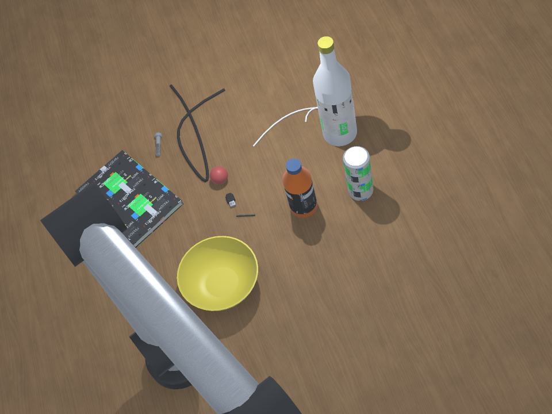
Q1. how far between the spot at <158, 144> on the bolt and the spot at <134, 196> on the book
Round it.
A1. 14 centimeters

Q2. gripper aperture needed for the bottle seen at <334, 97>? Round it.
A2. 7 centimeters

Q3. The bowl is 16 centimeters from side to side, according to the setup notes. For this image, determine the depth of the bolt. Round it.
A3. 198 centimeters

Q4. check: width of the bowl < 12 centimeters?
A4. No

